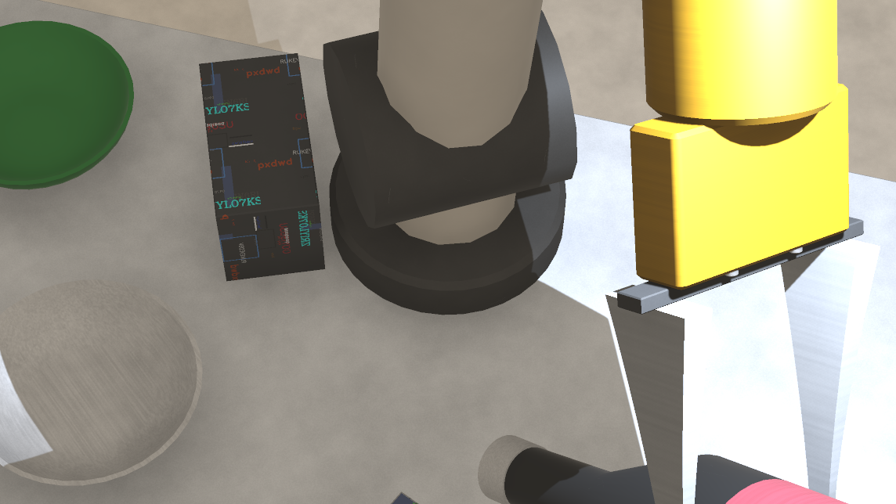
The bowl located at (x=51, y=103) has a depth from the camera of 50 inches.
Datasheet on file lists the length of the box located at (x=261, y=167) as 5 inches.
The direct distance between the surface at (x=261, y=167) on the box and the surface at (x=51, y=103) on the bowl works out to 7 inches.
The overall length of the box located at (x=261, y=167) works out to 5 inches.
